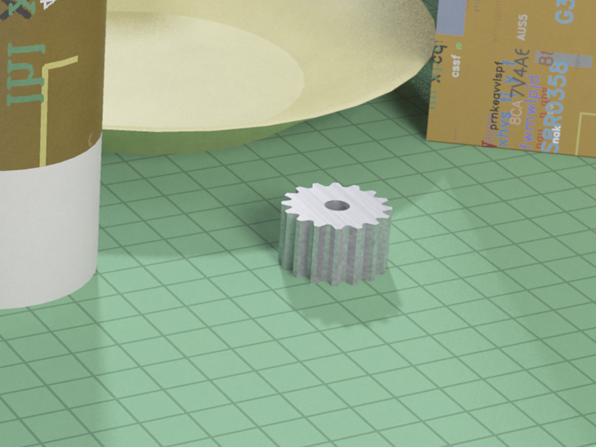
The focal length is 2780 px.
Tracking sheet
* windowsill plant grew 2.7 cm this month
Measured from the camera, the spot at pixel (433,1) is 96.7 cm away.
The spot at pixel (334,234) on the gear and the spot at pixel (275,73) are 14.4 cm apart.
